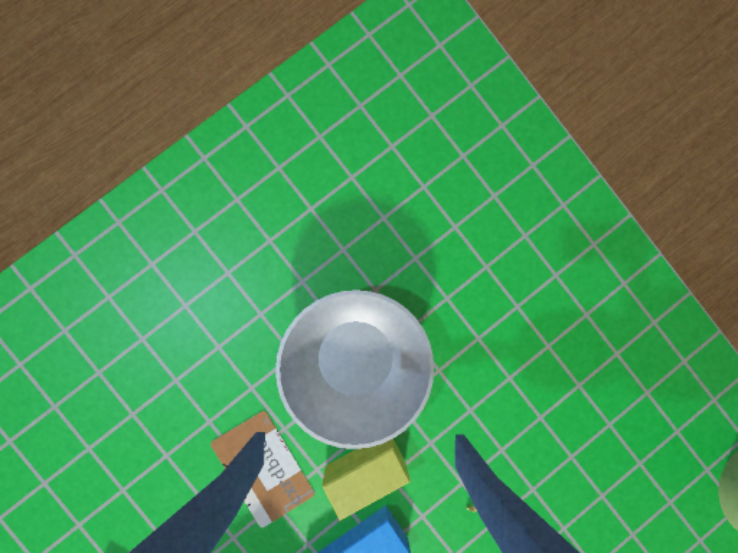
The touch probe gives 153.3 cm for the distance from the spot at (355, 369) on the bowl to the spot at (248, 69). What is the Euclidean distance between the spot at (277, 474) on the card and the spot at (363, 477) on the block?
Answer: 9.6 cm.
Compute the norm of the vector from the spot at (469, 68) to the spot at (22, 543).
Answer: 67 cm.
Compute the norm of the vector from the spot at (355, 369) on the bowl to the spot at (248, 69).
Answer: 153.3 cm.
